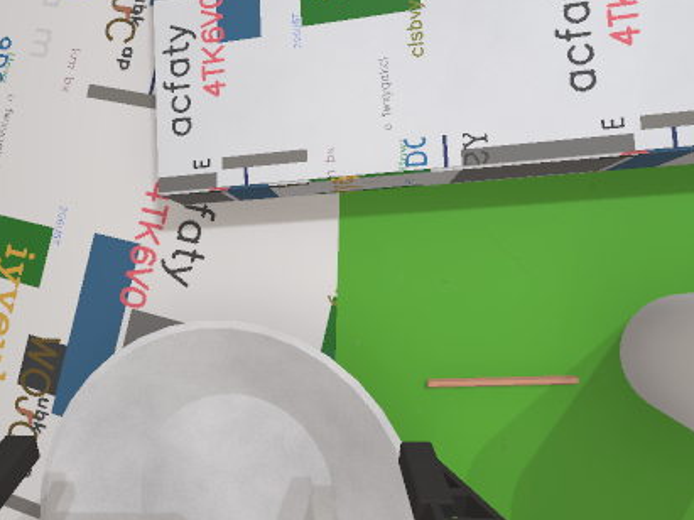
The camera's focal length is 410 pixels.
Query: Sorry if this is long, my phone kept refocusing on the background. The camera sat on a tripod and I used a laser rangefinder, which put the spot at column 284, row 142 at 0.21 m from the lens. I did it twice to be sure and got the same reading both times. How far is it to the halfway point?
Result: 0.105 m.
